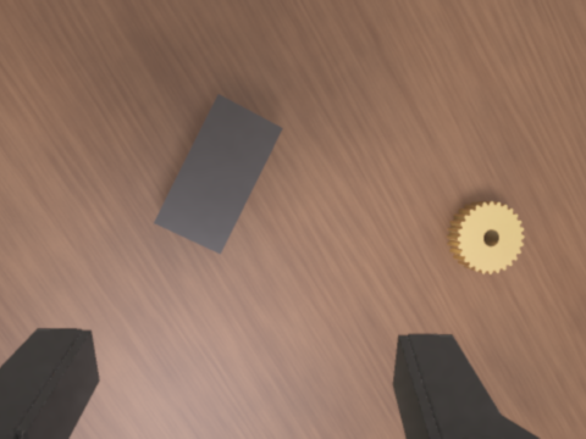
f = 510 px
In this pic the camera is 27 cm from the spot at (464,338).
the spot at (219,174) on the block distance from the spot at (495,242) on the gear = 14.3 cm
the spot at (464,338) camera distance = 27 cm
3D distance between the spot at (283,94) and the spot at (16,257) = 14.2 cm
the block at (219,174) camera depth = 21.9 cm
